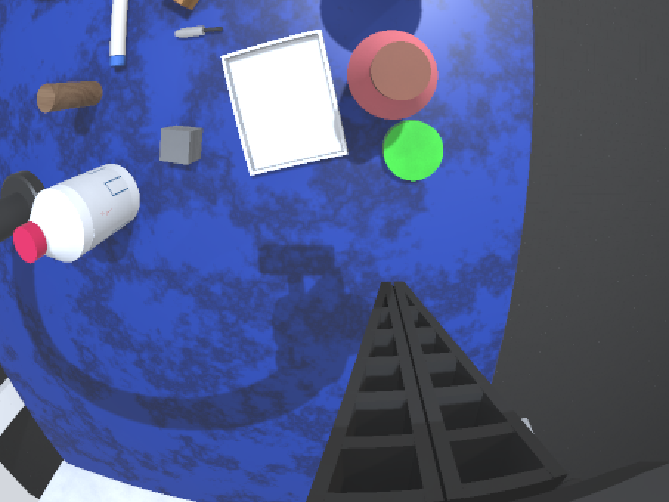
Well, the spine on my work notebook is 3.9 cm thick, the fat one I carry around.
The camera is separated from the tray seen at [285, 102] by 29.7 cm.
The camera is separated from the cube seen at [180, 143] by 29.1 cm.
